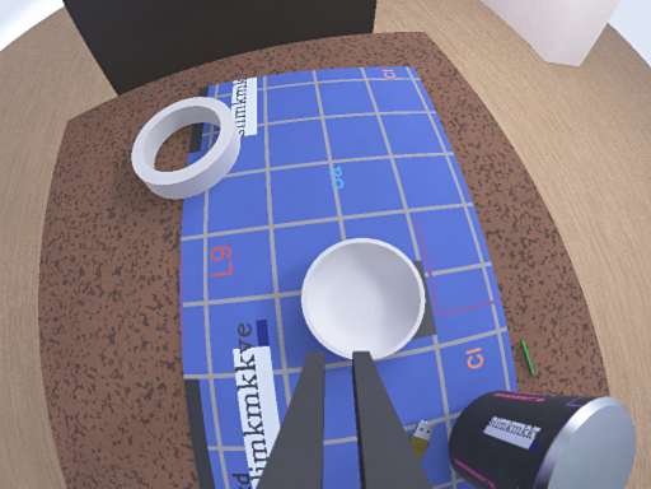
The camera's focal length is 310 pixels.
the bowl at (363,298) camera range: 21 centimetres
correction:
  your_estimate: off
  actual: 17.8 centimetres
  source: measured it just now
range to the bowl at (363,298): 17.8 centimetres
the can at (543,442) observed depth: 7.6 centimetres
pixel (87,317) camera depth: 17.5 centimetres
